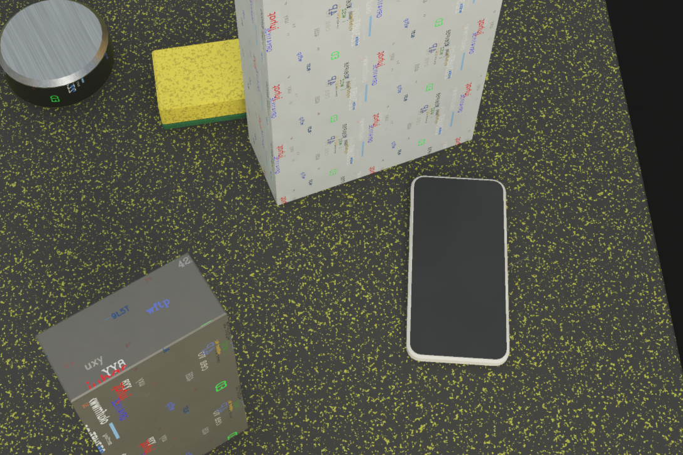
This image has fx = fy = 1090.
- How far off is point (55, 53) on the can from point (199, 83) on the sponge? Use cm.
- 11.2 cm
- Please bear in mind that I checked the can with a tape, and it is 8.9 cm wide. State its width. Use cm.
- 8.9 cm
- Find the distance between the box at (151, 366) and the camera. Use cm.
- 58.7 cm
